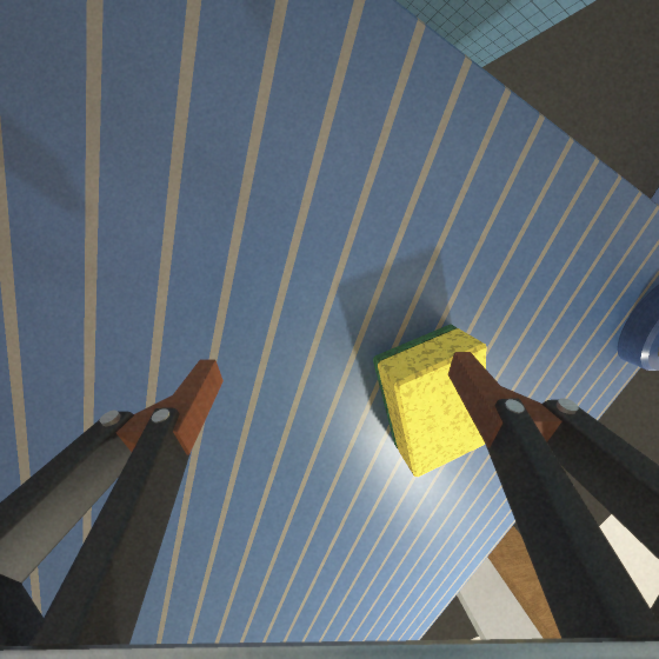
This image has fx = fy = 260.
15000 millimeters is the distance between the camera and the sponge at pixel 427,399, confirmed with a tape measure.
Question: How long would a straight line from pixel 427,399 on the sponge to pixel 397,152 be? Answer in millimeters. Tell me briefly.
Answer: roughly 131 millimeters

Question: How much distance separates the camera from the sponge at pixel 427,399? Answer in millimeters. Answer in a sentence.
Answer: That 15000 millimeters doesn't fit this picture. I'd estimate 156 millimeters.

